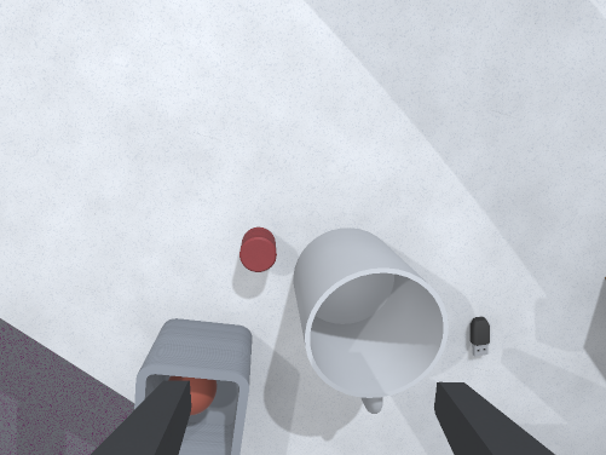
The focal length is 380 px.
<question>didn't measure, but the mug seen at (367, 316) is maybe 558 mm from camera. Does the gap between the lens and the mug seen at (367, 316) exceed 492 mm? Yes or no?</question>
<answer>no</answer>
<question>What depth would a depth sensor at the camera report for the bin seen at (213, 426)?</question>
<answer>328 mm</answer>
